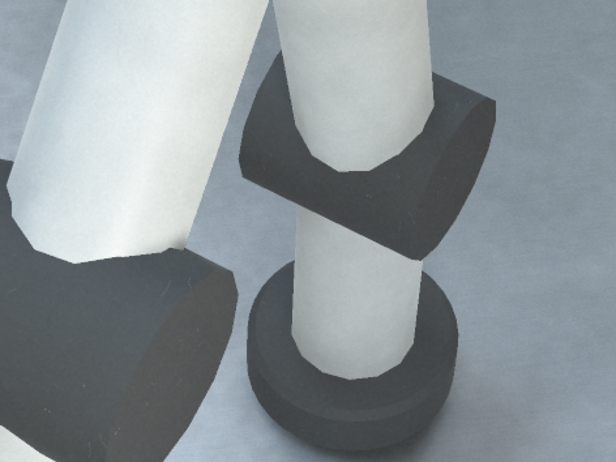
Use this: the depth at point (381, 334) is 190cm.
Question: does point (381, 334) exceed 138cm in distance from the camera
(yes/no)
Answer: Yes

